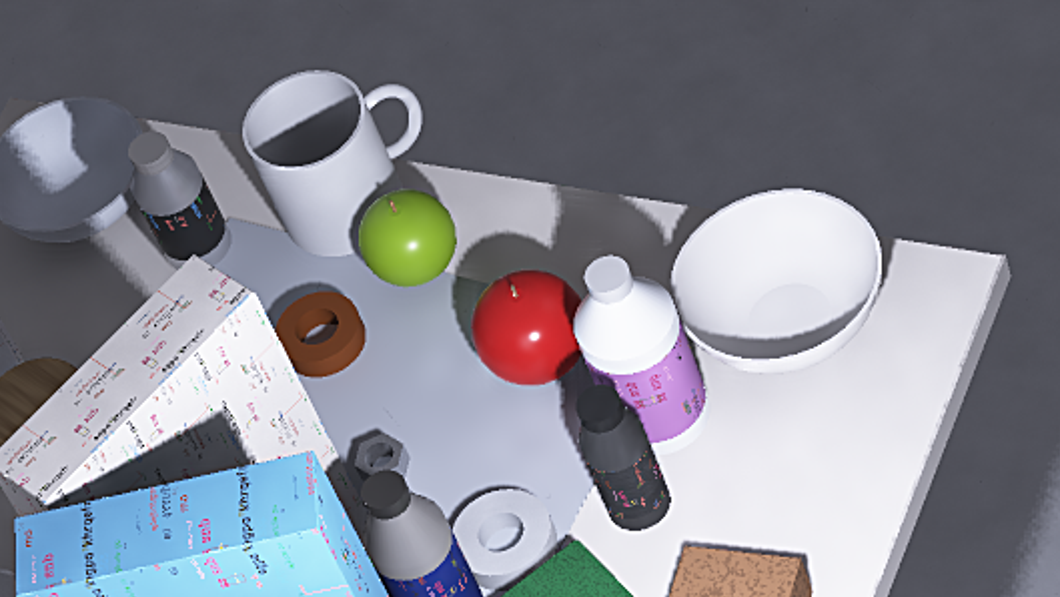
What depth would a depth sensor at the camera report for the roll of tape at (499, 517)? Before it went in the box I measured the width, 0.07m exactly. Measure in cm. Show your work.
Real size = 7.0 cm, as given
Edges: (465, 557), (548, 516)
Size in pixels = sqrt((548 - 465)^2 + (557 - 516)^2) = 93 px
Focal length ≈ 4050 px
Distance = focal length * real size / size in pixels = 4050 * 7.0 / 93 = 304.8 cm
